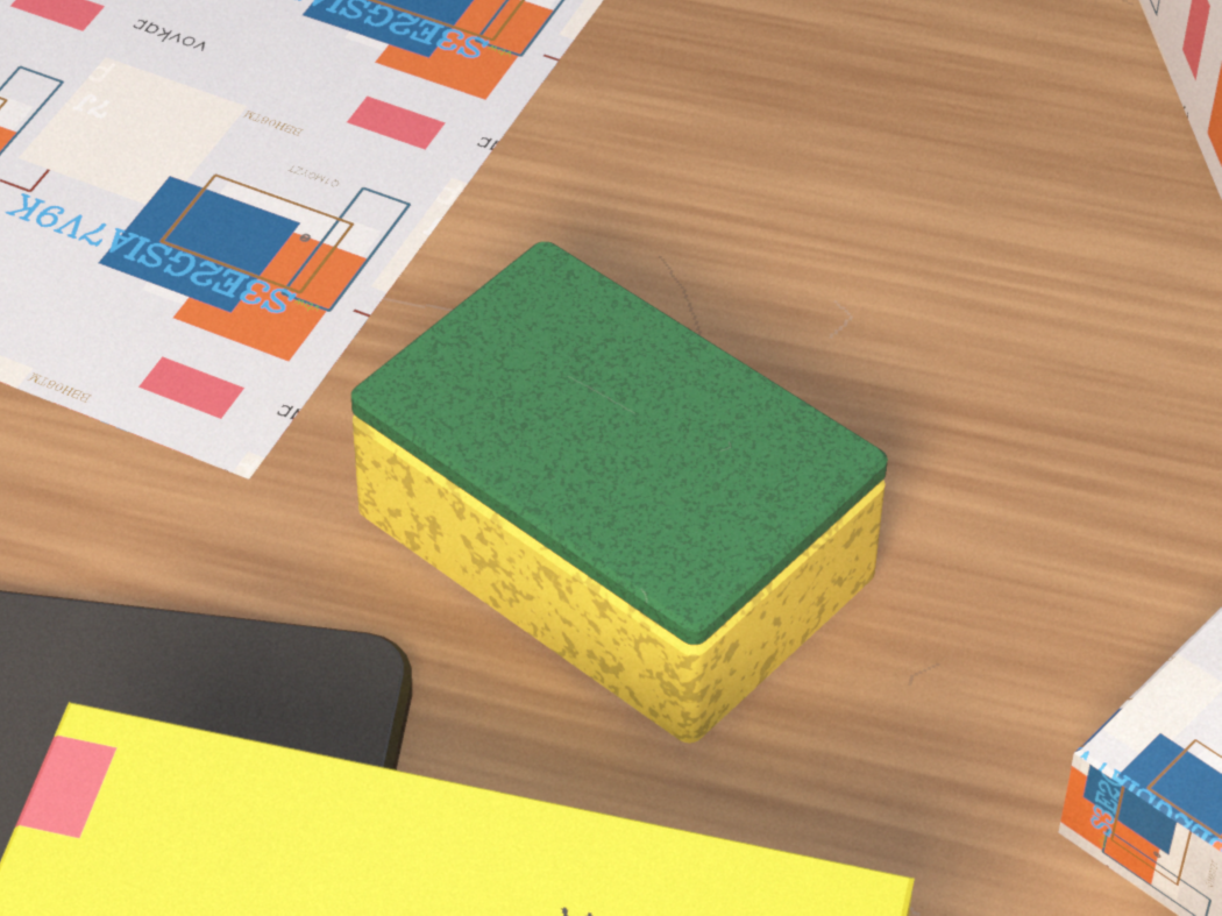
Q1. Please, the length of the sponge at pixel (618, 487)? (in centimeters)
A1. around 9.4cm

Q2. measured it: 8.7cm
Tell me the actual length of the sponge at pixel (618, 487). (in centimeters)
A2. 8.7cm

